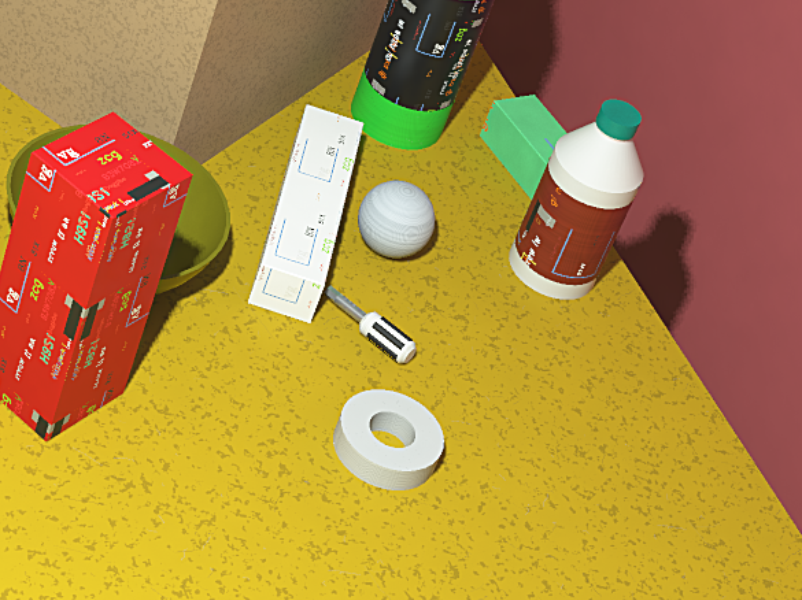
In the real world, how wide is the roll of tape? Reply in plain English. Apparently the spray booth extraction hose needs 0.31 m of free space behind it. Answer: Around 0.07 m across.
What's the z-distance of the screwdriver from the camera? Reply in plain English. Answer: It's roughly 1.57 m from the lens.
